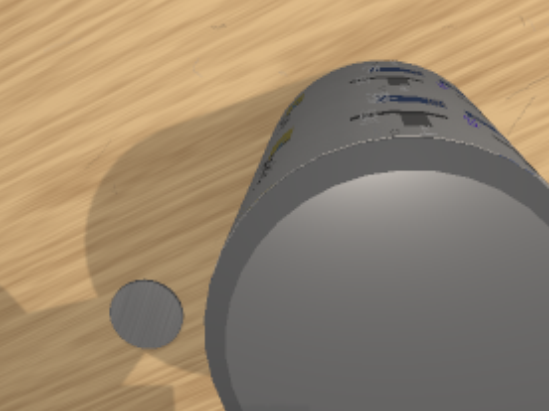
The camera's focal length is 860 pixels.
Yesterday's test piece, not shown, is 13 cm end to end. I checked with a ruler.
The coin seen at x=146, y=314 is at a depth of 26.6 cm.
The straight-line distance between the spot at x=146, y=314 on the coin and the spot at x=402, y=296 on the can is 14.9 cm.
